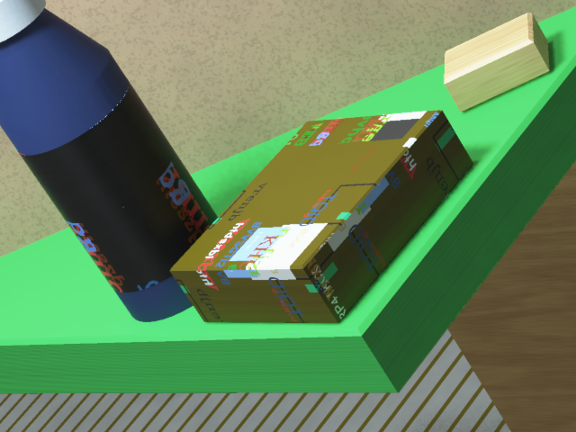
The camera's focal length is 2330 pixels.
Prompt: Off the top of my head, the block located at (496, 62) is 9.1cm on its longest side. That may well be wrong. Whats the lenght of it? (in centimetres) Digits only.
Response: 4.3

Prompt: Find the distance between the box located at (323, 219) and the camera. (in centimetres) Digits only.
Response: 82.1

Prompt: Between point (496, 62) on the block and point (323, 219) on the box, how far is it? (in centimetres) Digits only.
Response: 11

